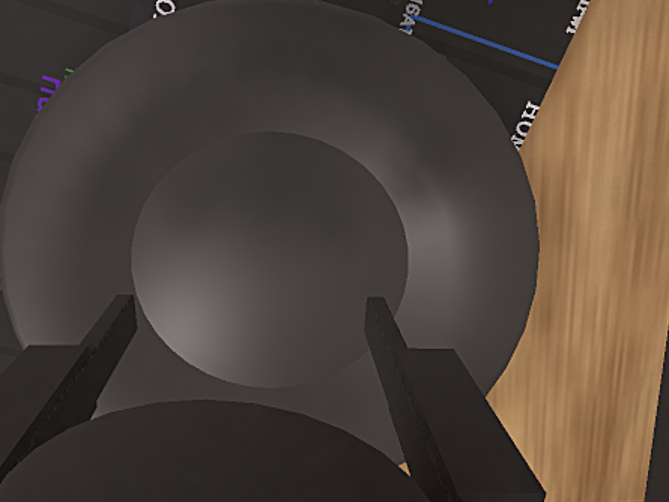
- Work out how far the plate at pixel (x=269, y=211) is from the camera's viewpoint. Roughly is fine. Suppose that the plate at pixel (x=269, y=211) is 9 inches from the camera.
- 9 inches
